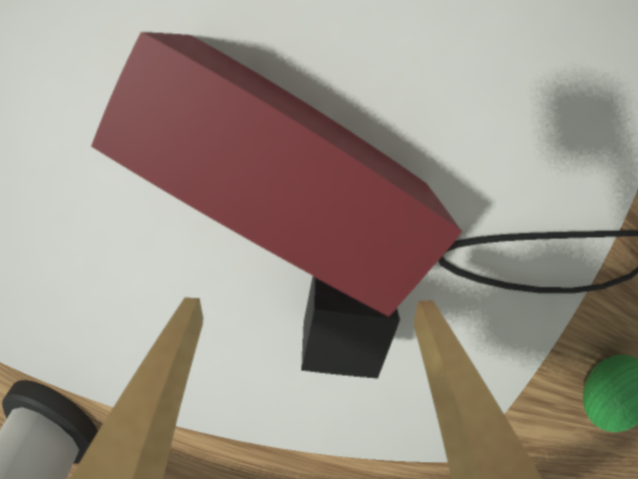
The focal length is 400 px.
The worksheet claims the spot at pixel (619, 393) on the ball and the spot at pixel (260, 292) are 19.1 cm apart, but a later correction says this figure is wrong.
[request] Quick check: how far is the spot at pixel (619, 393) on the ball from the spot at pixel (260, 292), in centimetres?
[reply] Approx. 23.8 cm
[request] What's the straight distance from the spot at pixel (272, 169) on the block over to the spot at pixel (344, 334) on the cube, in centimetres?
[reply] Approx. 8.2 cm
